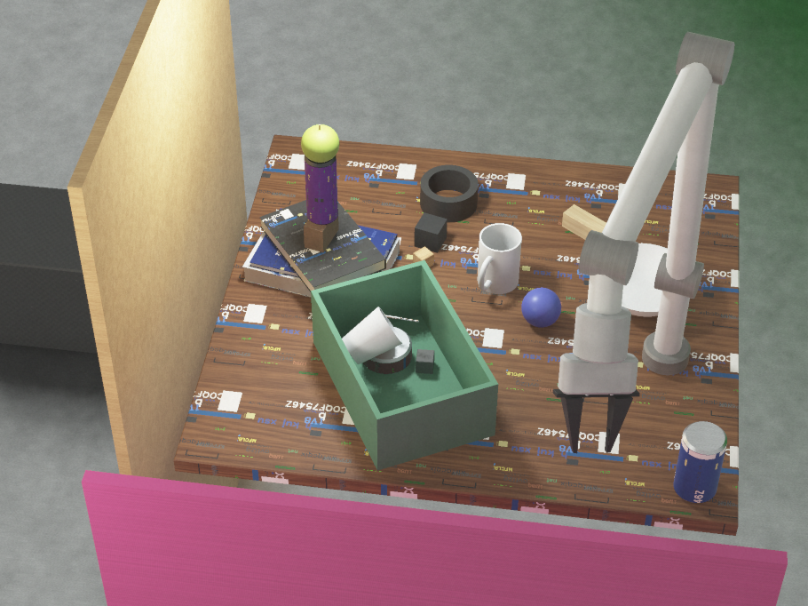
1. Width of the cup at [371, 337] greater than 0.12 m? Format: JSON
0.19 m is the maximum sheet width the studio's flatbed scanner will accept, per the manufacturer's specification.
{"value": false}
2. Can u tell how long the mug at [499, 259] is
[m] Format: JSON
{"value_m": 0.12}
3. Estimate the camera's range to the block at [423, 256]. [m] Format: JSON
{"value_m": 2.91}
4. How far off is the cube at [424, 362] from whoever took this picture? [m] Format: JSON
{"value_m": 2.73}
